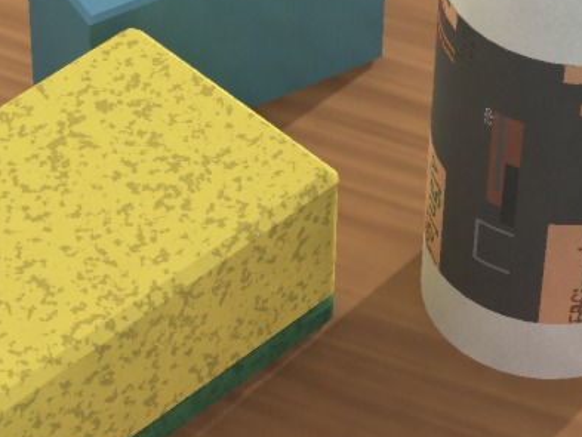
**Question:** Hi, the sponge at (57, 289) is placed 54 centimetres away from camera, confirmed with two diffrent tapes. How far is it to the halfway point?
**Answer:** 27 centimetres

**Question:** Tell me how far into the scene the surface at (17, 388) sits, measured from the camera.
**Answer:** around 52.5 centimetres

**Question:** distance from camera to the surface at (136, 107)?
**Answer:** around 57.2 centimetres

